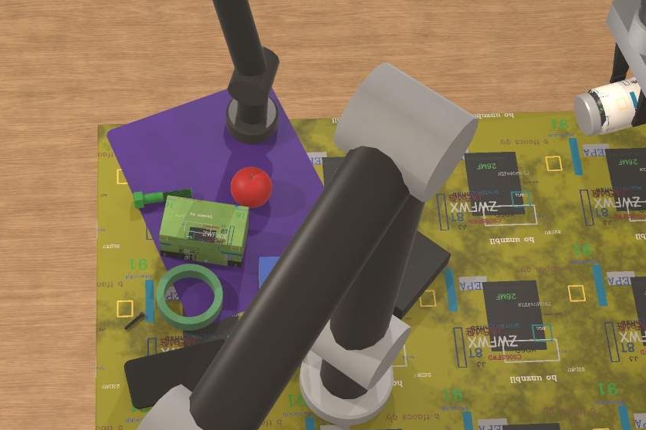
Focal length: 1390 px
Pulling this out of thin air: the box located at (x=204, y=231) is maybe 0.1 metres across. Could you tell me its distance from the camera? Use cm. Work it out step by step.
Real size ≈ 12.6 cm
Edge pixels: (161, 224), (245, 237)
Size in pixels = sqrt((245 - 161)^2 + (237 - 224)^2) = 85 px
Distance = focal length * real size / size in pixels = 1390 * 12.6 / 85 = 206.0 cm
